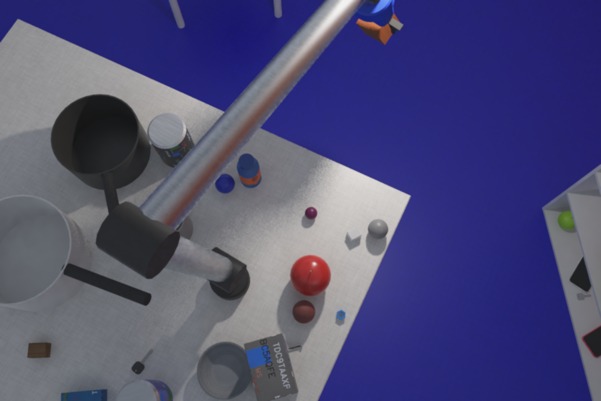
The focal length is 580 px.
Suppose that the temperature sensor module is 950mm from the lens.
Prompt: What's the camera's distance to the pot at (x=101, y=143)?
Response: The distance between the lens and the pot at (x=101, y=143) is 1203mm.

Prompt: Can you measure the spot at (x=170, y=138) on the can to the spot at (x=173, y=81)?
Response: Between the spot at (x=170, y=138) on the can and the spot at (x=173, y=81), the distance is 1162mm.

